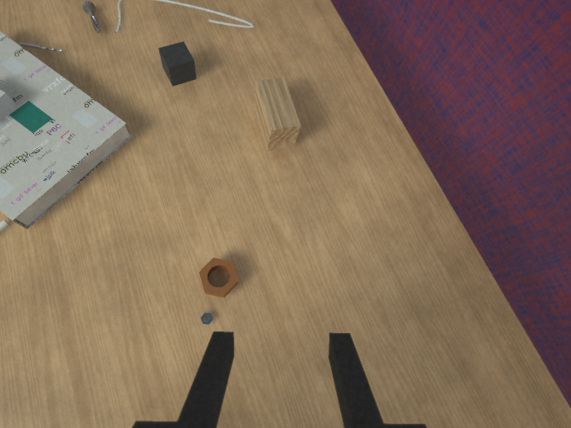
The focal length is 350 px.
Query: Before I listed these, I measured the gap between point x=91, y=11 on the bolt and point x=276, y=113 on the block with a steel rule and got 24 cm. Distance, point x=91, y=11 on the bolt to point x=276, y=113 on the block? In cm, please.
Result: 24 cm
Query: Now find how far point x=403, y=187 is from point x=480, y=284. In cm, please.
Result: roughly 11.8 cm
